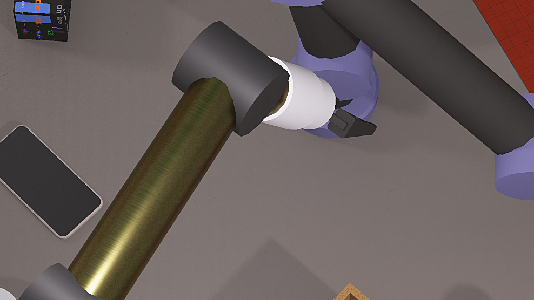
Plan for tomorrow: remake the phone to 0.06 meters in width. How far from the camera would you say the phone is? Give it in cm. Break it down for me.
Physical size ≈ 7.2 cm
Opposite edges: (22, 202), (63, 160)
Size in pixels = √((63 − 22)² + (202 − 160)²) = 59 px
Focal length ≈ 2310 px
Depth = focal length × physical size ÷ size in pixels = 2310 × 7.2 ÷ 59 = 281.9 cm
